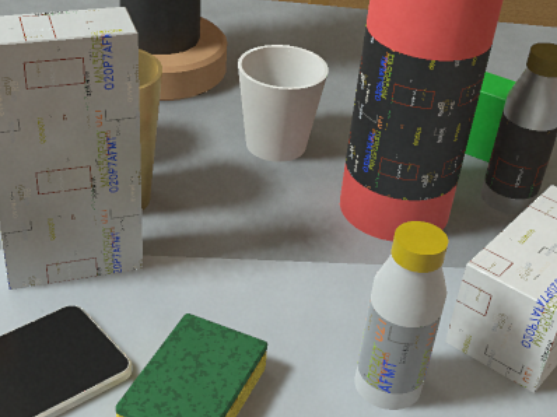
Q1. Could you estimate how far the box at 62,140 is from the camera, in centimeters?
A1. Around 56.8 cm.

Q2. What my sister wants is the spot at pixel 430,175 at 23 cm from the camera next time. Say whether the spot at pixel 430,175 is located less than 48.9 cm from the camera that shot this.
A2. No.

